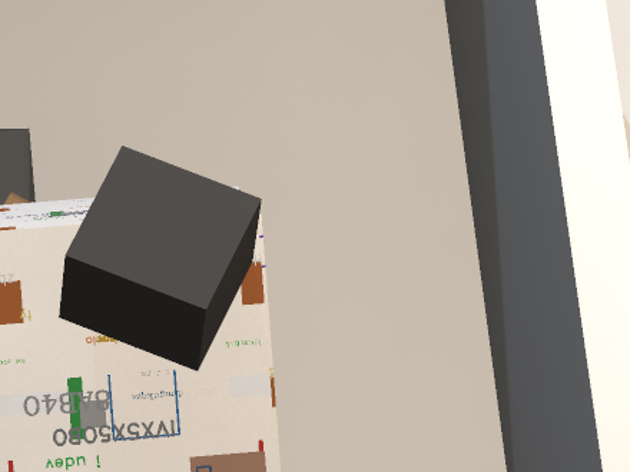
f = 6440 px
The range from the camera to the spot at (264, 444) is 1.3 m.
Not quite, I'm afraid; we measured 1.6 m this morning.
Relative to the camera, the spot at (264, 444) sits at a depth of 1.6 m.
